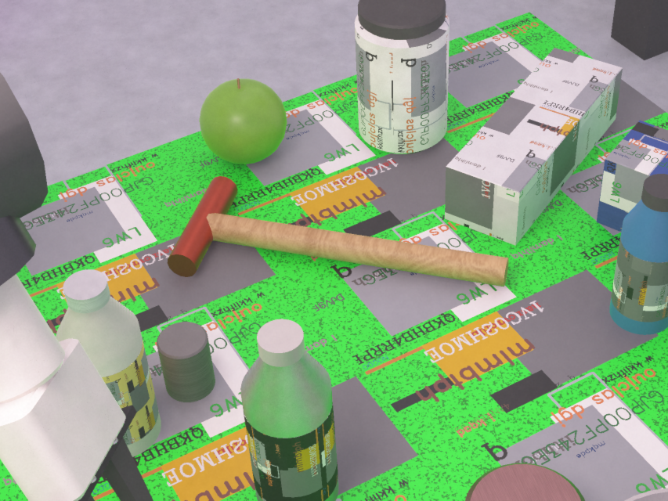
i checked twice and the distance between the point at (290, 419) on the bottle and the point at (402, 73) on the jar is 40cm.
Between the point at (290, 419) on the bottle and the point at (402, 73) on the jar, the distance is 40cm.
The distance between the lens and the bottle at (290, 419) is 72.3cm.
